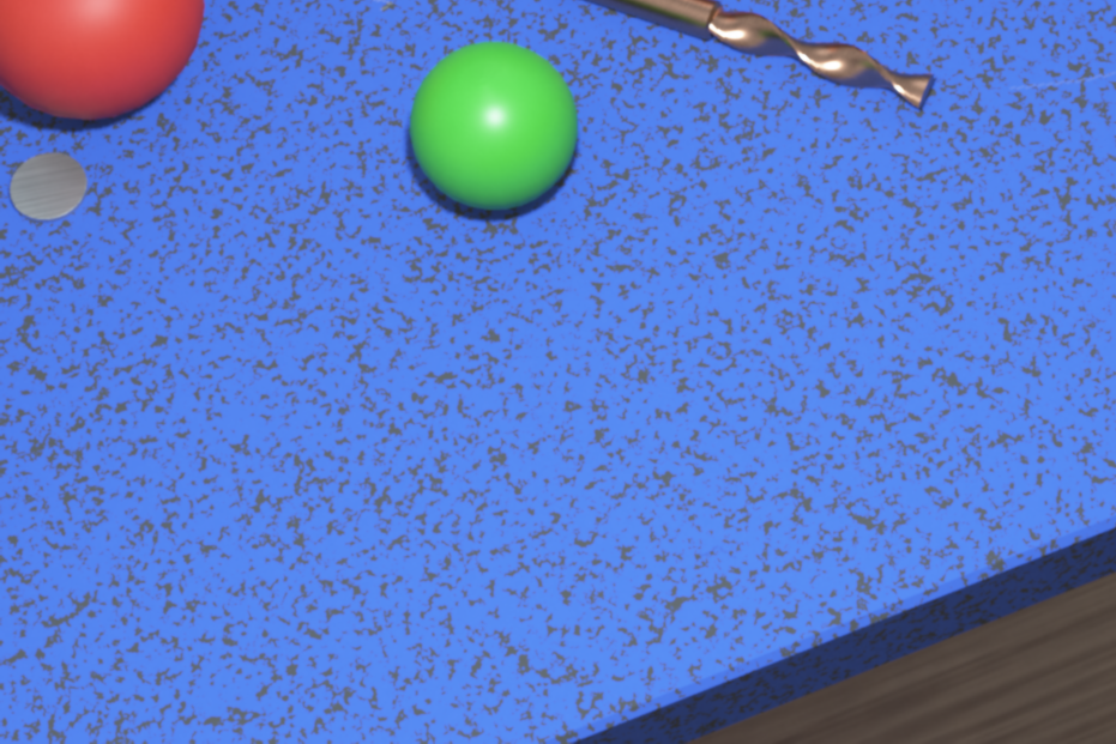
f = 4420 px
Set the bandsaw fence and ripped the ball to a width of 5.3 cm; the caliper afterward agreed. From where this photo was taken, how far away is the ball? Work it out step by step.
True size ≈ 5.3 cm (your figure)
Endpoints: (410, 125), (577, 125)
Size in the image = 577 - 410 = 167 px
Depth = focal length · true size / size in the image = 4420 · 5.3 / 167 = 140.3 cm
